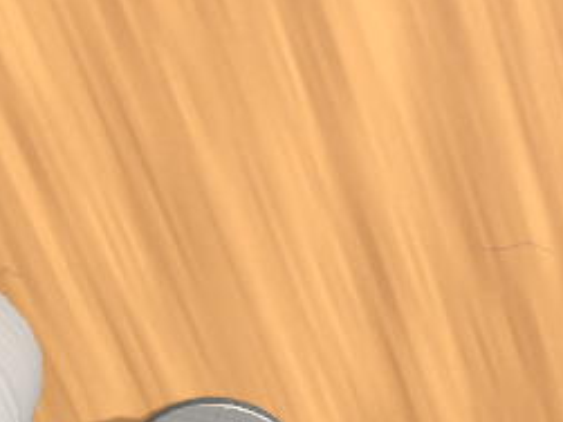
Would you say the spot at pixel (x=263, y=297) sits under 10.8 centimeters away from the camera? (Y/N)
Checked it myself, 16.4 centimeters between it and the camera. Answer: N.
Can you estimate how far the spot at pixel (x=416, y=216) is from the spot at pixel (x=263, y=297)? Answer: ~2.4 centimeters.
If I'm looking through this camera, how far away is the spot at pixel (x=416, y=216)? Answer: ~15.9 centimeters.
